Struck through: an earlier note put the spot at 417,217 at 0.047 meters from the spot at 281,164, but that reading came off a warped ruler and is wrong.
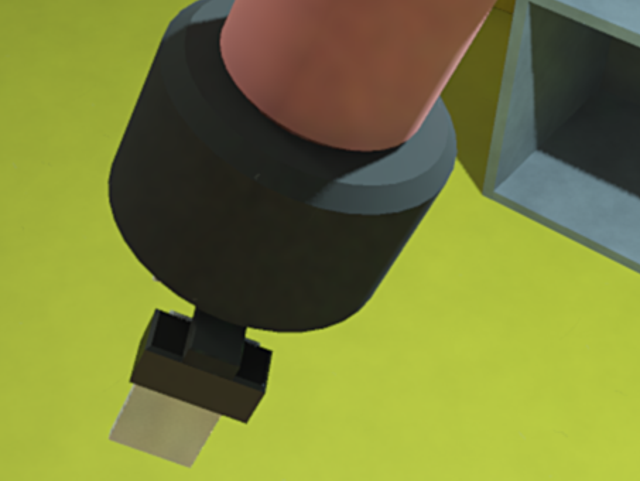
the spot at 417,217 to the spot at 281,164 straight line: 0.038 meters
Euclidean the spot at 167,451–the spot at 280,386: 0.989 meters
